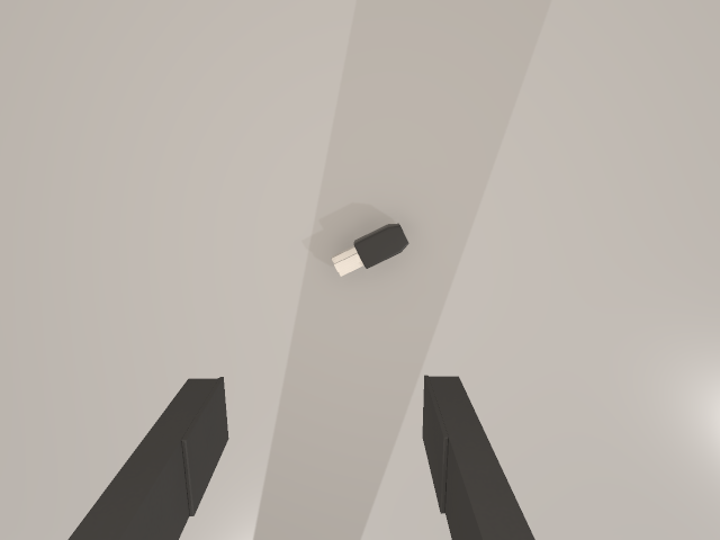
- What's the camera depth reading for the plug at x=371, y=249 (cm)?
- 25.4 cm.
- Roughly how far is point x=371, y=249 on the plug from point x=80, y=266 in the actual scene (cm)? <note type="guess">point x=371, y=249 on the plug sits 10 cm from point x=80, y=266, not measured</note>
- 16.9 cm.
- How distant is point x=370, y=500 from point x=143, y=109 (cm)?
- 27.5 cm.
